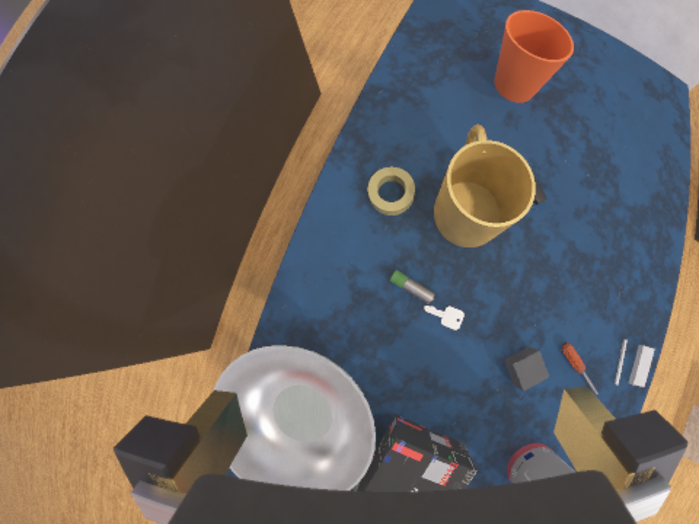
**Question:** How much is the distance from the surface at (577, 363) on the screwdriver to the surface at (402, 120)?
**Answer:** Roughly 36.2 cm in a straight line.

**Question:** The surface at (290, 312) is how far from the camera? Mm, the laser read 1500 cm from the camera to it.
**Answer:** Roughly 39.4 cm. The 1500 cm figure must have the wrong number or unit.

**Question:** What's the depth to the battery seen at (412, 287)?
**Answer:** 36.5 cm.

